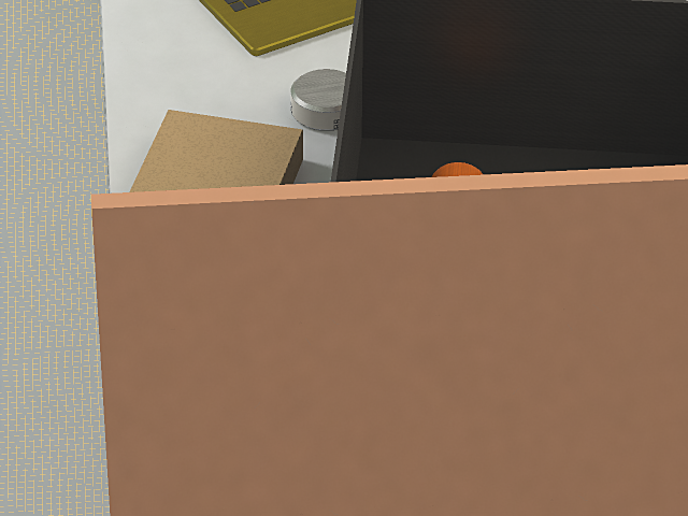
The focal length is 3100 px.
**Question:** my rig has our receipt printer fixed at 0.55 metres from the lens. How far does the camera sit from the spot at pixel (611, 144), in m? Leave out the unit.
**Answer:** 3.65

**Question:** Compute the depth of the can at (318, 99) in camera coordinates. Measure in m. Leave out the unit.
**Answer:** 3.68

